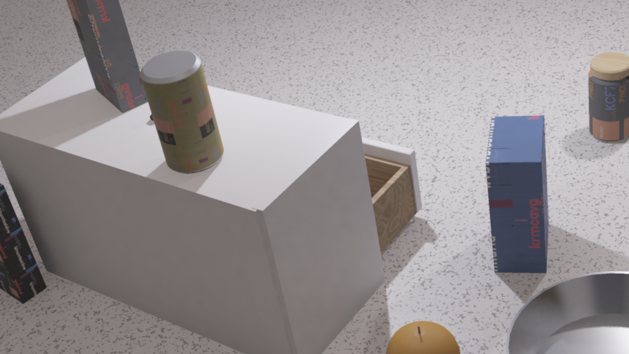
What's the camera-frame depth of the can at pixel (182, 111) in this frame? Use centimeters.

107.2 centimetres.

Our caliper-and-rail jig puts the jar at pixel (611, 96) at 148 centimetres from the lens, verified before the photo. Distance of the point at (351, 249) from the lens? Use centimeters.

Depth: 126.9 centimetres.

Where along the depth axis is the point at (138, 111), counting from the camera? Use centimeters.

The depth is 132.2 centimetres.

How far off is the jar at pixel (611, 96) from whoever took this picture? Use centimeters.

148 centimetres from the camera.

